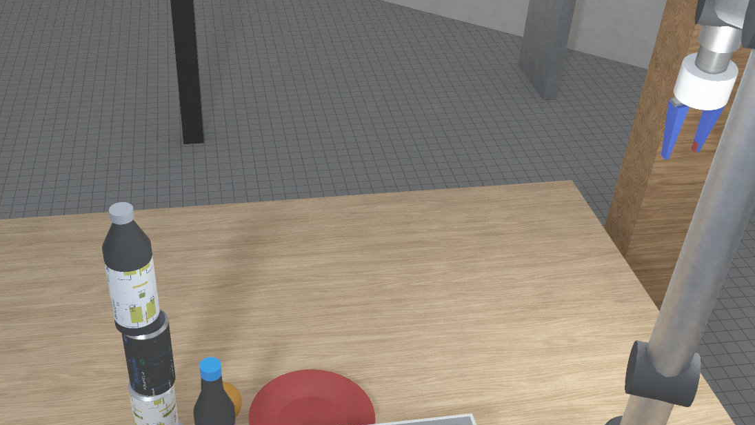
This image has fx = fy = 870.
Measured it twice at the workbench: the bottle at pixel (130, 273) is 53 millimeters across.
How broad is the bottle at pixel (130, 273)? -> 53 millimeters
